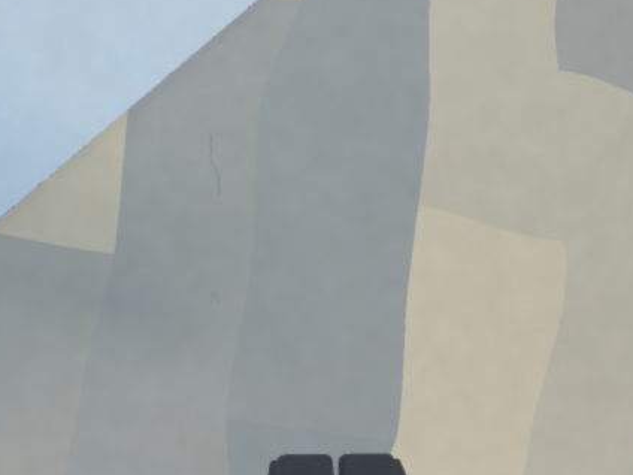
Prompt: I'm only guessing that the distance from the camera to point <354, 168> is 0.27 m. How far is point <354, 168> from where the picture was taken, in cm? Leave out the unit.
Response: 19.8

